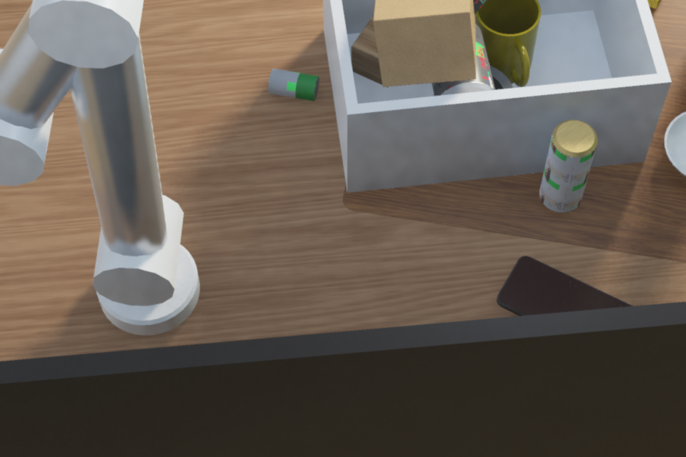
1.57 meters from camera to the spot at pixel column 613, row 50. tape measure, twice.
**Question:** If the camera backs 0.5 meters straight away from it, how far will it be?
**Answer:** That would be 2.07 meters.

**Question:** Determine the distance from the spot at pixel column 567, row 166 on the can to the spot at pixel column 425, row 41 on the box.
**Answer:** 0.19 meters

